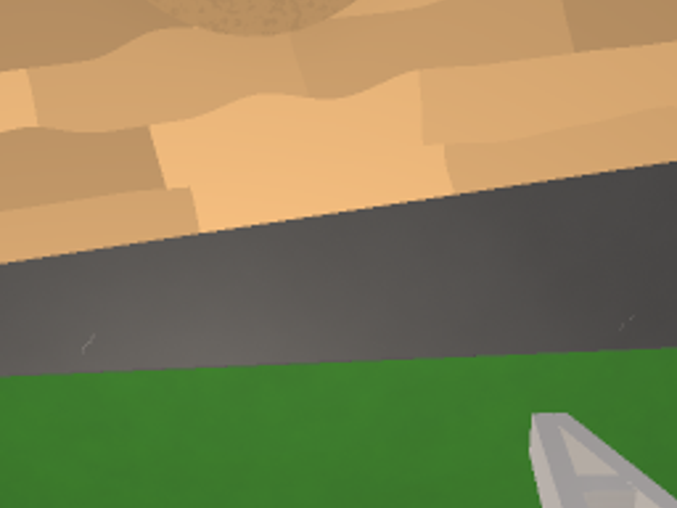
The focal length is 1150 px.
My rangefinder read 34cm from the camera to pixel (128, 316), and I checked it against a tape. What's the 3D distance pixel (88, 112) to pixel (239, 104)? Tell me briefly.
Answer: 4cm
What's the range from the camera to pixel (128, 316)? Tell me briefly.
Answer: It's 34cm away.
